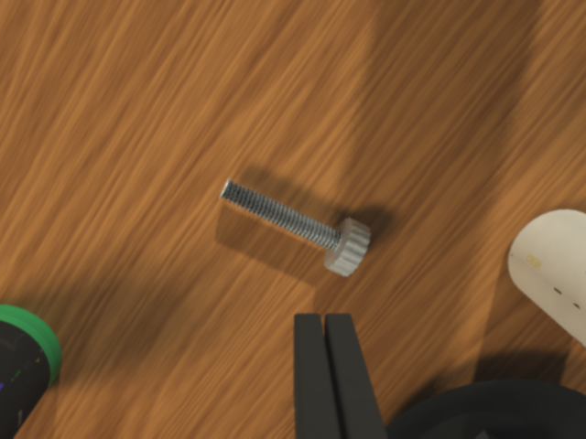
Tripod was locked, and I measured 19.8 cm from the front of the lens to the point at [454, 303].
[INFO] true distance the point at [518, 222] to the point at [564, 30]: 7.2 cm.
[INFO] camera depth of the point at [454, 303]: 19.8 cm.
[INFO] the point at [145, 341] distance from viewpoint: 19.7 cm.
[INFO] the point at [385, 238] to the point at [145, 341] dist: 11.1 cm.
